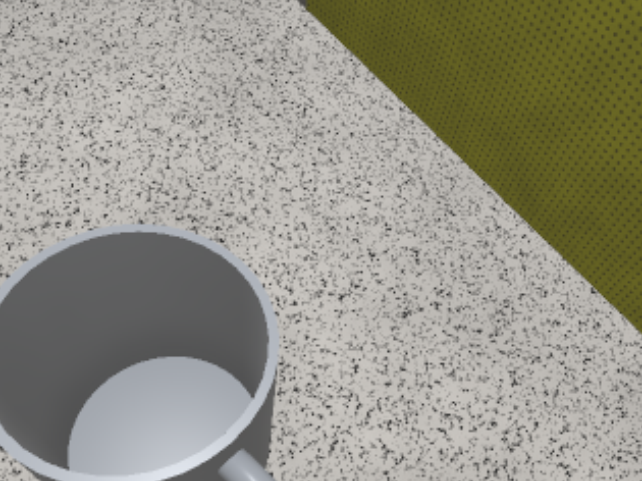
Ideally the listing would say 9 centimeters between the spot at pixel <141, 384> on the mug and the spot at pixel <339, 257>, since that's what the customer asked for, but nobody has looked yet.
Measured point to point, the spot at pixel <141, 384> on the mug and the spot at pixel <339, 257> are 11 centimeters apart.
